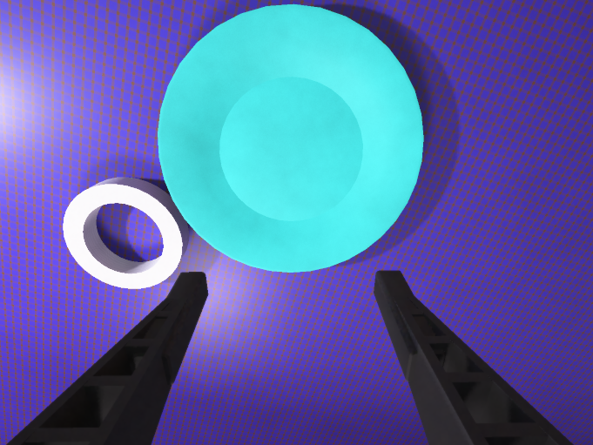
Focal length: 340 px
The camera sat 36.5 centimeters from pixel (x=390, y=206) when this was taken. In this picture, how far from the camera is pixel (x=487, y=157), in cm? 36.7 cm.
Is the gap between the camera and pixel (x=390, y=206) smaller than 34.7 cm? No
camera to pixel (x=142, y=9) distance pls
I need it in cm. That's 30.9 cm.
